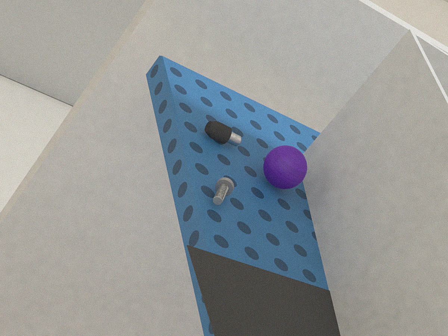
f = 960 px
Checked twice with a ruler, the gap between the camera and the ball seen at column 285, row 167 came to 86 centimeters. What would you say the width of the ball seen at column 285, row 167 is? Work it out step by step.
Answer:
Depth ≈ 86.0 cm (from the question)
Edges: (263, 167), (307, 167)
Size in pixels = 307 - 263 = 44 px
True size = depth · size in pixels / focal length = 86.0 · 44 / 960 = 3.9 cm
